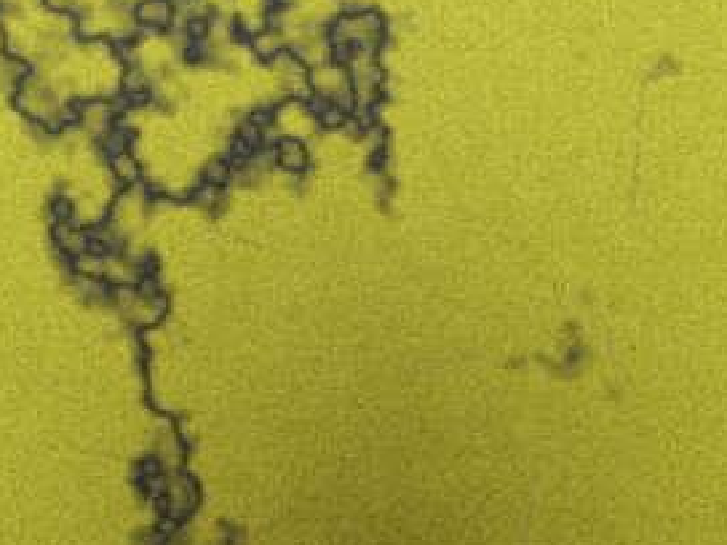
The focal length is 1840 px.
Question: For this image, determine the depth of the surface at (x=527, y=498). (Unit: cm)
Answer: 22.3 cm.

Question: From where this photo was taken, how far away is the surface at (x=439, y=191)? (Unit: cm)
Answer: 21.5 cm.

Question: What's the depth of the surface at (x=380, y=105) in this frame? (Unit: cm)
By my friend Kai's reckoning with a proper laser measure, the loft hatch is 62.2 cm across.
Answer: 21.3 cm.

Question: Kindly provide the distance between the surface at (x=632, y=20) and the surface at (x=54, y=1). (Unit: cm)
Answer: 6.6 cm.

